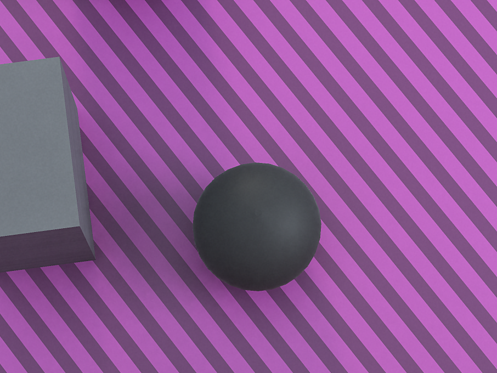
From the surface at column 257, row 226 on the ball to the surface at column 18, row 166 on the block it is 3 inches.
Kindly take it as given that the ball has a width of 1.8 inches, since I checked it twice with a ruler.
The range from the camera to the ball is 19.8 inches.
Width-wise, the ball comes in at 1.8 inches.
